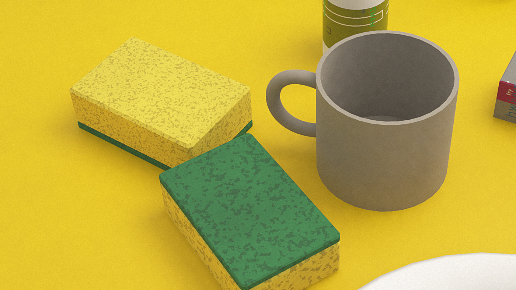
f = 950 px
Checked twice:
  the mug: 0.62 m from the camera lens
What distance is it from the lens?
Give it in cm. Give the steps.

Distance from the camera ≈ 62.0 cm, as given
Answer: 62.0 cm
